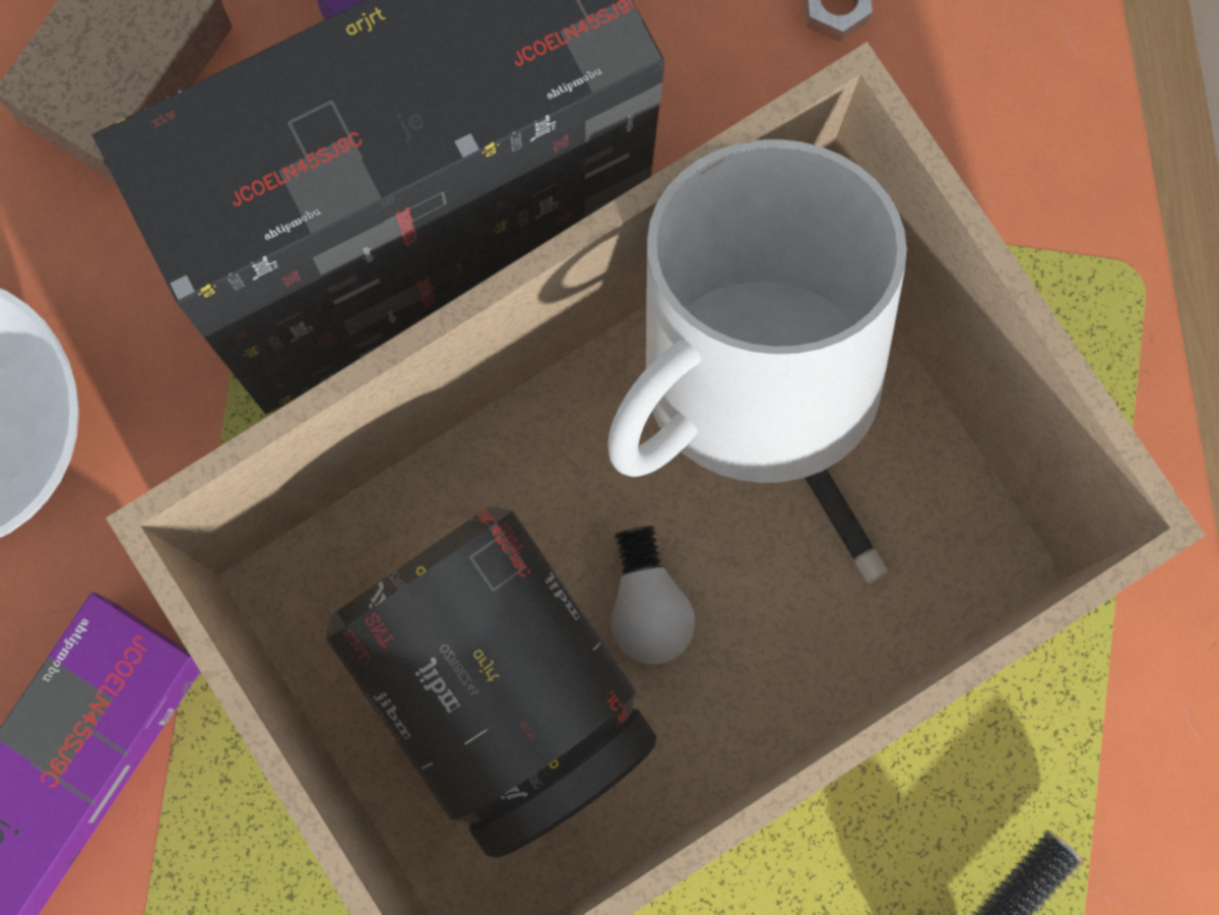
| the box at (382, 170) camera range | 28.8 inches |
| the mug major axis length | 4.7 inches |
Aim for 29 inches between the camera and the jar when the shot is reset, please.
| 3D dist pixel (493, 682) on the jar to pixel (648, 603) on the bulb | 4.5 inches |
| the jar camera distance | 31.1 inches |
